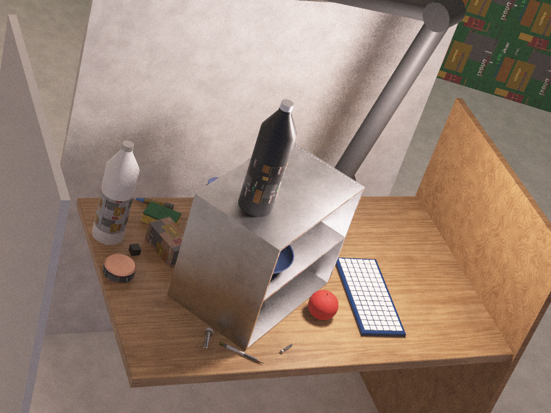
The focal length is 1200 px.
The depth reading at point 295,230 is 2.9 m.
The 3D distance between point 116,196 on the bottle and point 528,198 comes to 1.1 m.
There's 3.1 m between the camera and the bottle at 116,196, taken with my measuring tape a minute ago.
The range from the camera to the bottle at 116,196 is 3.1 m.
